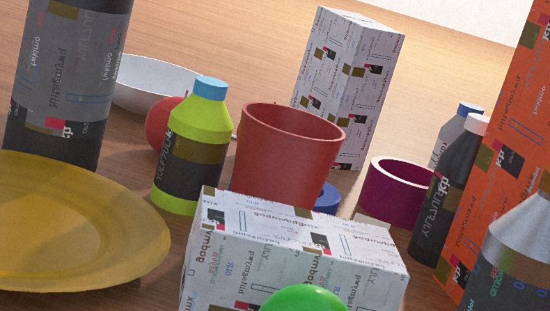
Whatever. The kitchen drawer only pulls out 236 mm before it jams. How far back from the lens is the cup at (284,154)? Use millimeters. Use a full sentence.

The camera sees the cup at (284,154) at a depth of 688 mm.

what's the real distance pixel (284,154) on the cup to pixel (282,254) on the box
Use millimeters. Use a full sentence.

A string stretched from pixel (284,154) on the cup to pixel (282,254) on the box would measure 121 mm.

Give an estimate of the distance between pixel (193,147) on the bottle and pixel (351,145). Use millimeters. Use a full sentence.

The vector from pixel (193,147) on the bottle to pixel (351,145) has a length of 322 mm.

